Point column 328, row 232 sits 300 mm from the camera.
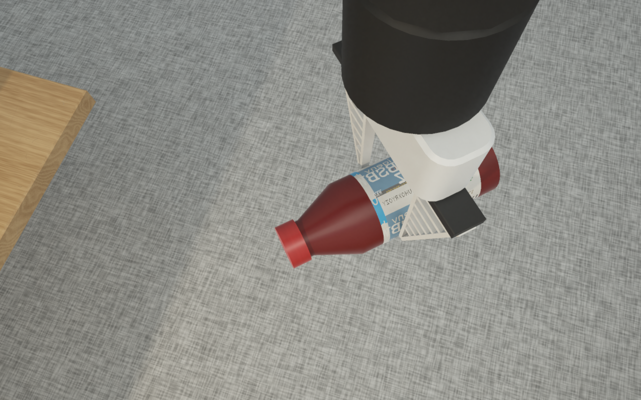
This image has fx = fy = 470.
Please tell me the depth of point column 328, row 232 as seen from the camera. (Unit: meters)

0.3 m

